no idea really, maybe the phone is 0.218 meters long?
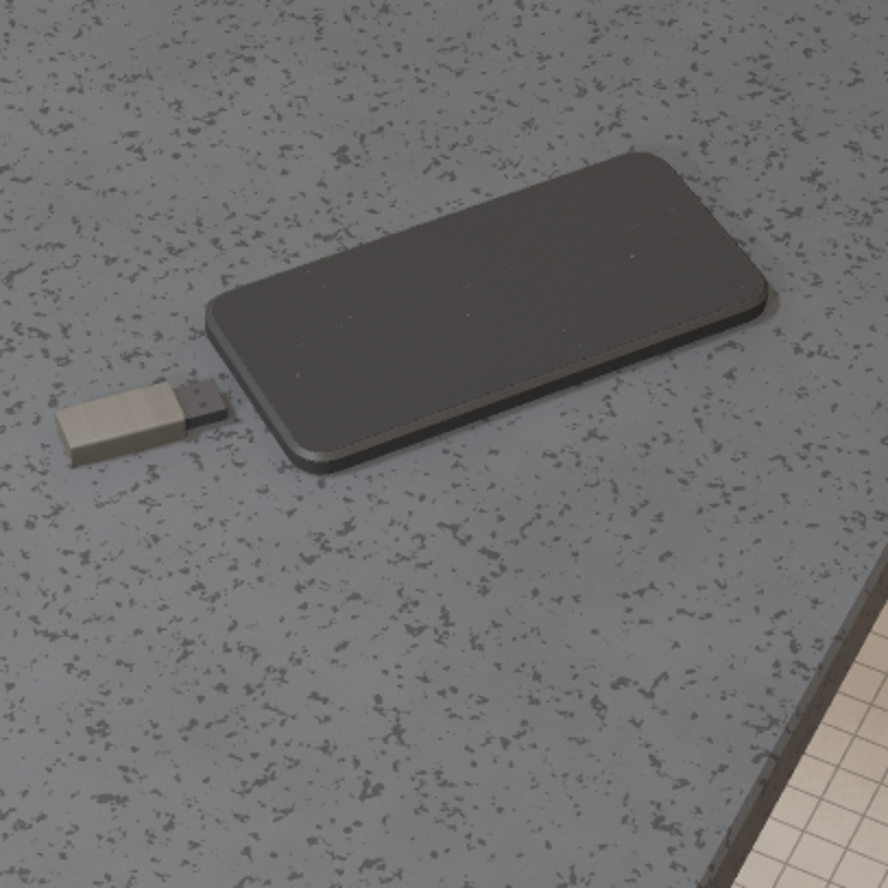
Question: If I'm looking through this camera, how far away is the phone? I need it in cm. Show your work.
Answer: True size ≈ 14.5 cm
Edge pixels: (245, 394), (724, 228)
Size in pixels = √((724 − 245)² + (394 − 228)²) = 507 px
Focal length ≈ 3100 px
Distance from the camera = focal length × true size ÷ size in pixels = 3100 × 14.5 ÷ 507 = 88.7 cm
